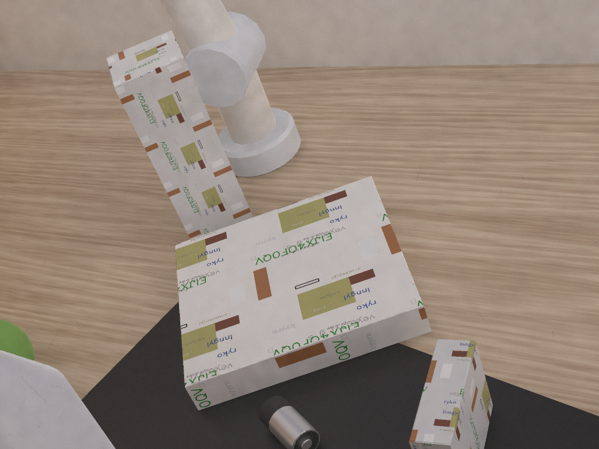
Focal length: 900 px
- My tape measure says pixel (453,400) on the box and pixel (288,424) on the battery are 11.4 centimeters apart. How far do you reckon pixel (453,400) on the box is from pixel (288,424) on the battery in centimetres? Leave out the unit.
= 11.4
